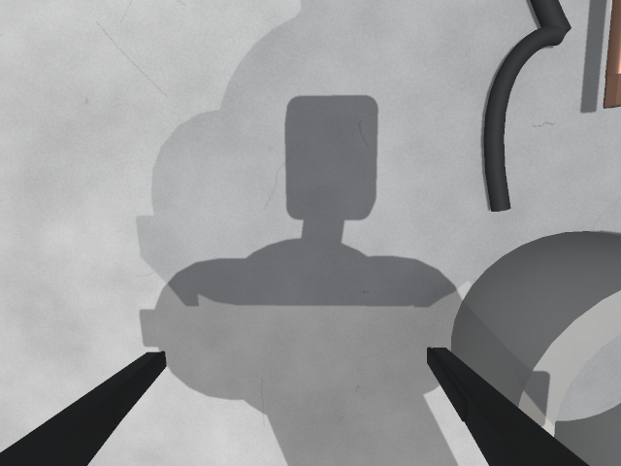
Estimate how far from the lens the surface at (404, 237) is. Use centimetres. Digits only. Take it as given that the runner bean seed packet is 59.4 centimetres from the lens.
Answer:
13.1
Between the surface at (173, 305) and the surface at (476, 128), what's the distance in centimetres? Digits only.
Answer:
15
